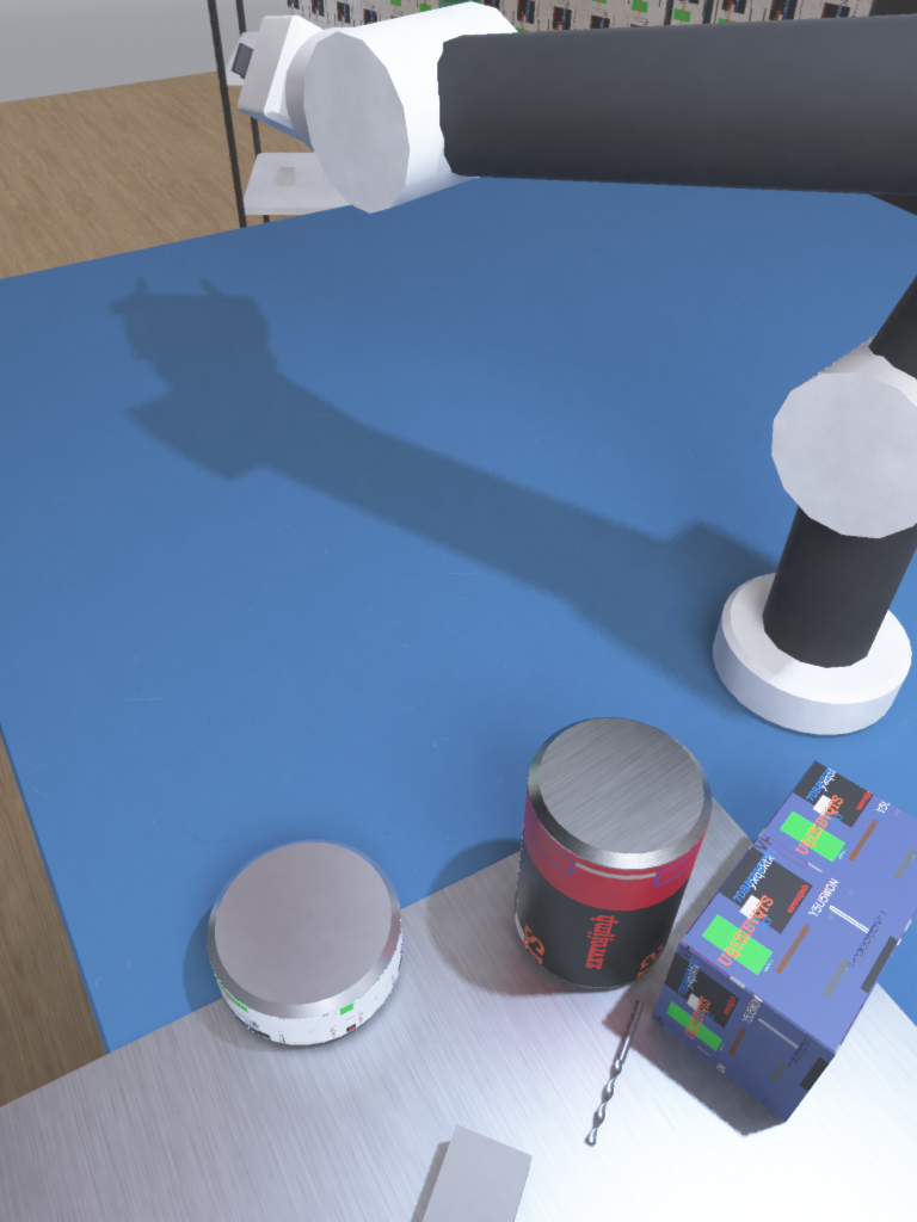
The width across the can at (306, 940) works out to 82 mm.
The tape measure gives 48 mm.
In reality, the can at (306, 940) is 48 mm wide.
